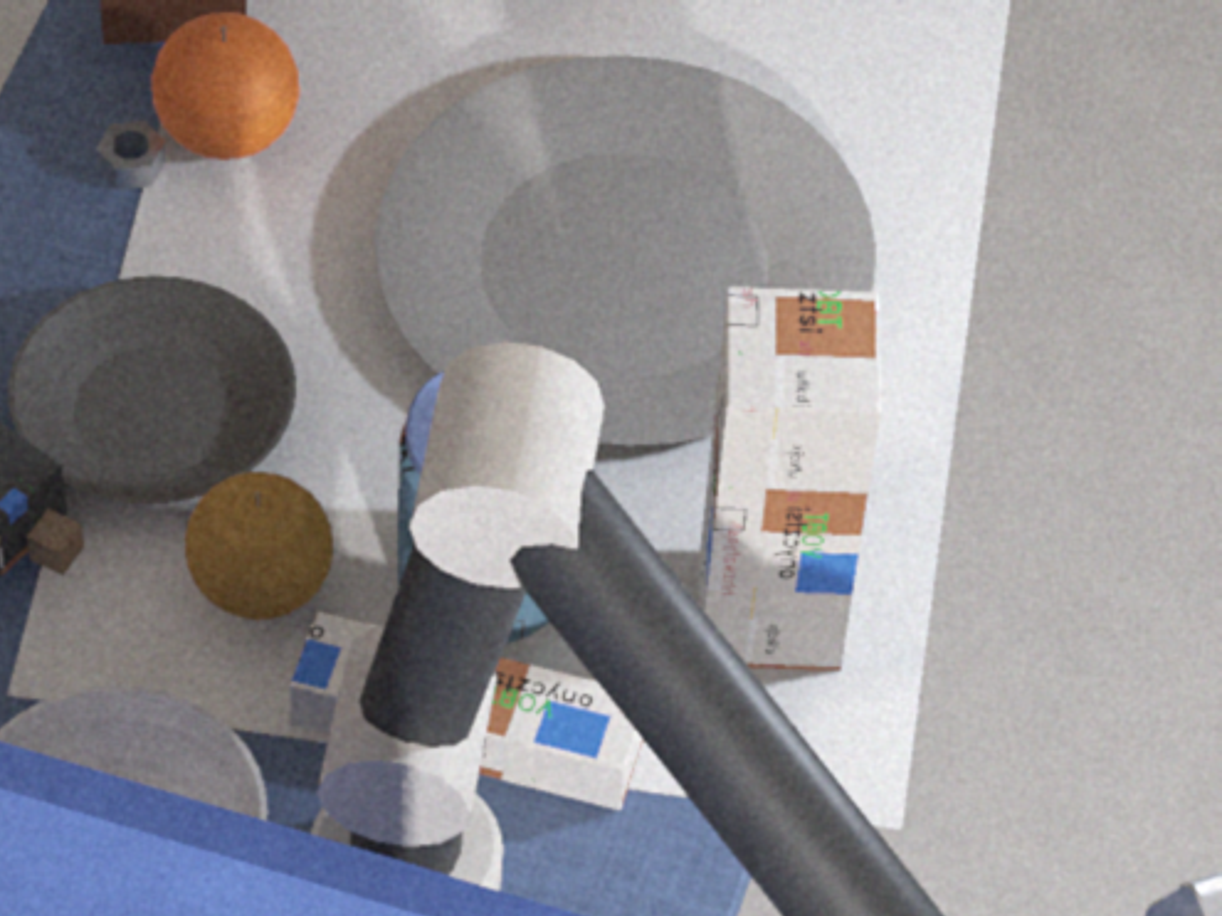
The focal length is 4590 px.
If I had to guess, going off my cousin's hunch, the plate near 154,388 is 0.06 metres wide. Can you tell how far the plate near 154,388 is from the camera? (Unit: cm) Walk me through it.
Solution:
Real size ≈ 14.6 cm
Edges: (8, 390), (295, 390)
Size in pixels = 295 - 8 = 287 px
Distance = focal length × real size / size in pixels = 4590 × 14.6 / 287 = 233.5 cm
